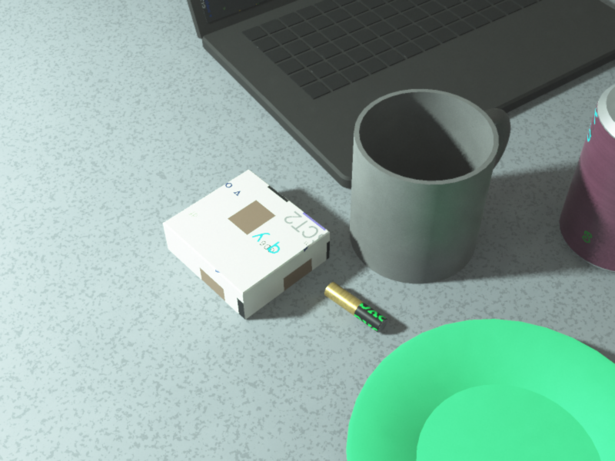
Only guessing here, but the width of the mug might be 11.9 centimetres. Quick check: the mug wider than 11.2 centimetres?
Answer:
no
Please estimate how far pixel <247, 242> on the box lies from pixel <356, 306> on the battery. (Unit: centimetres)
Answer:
8.1 centimetres
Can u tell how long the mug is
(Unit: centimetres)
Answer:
12.6 centimetres
